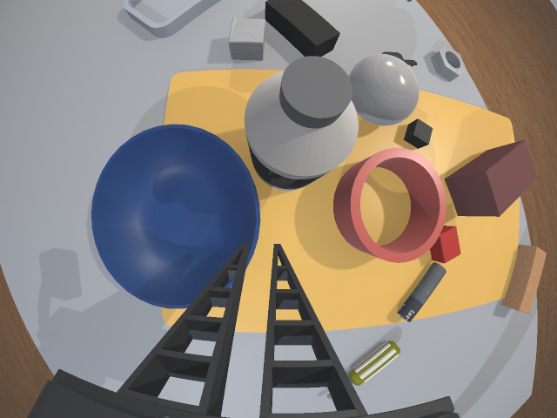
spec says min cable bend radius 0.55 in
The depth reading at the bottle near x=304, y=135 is 5 in.
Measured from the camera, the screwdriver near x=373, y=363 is 9 in away.
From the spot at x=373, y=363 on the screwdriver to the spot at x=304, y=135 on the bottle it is 9 in.
